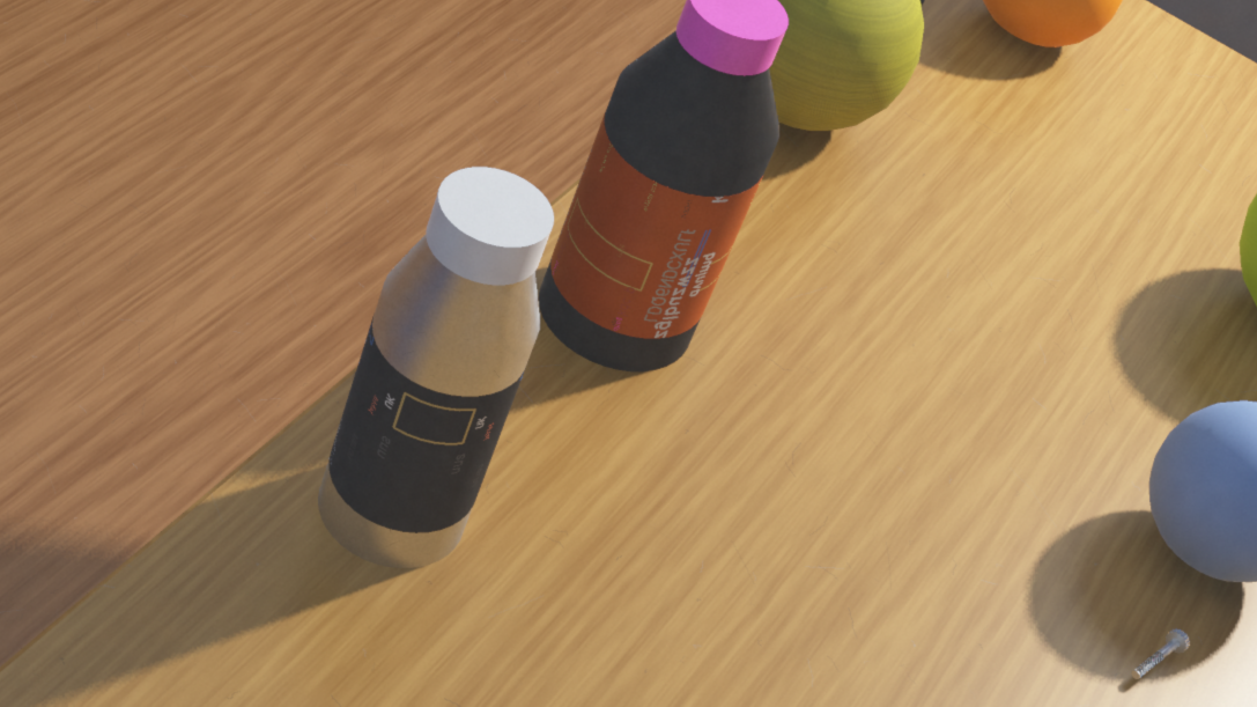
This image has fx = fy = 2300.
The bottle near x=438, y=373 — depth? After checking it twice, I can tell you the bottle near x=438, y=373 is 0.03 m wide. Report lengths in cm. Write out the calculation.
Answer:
Real size = 3.0 cm, as given
Edges: (365, 340), (514, 394)
Size in pixels = √((514 - 365)² + (394 - 340)²) = 158 px
Depth = focal length × real size / size in pixels = 2300 × 3.0 / 158 = 43.7 cm
